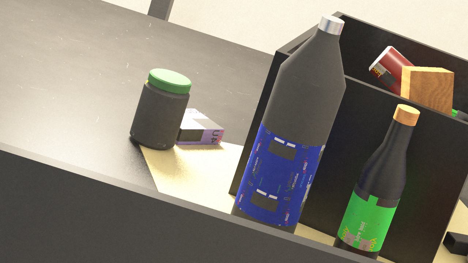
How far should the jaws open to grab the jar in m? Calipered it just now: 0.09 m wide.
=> 0.09 m
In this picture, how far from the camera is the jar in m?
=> Around 2.34 m
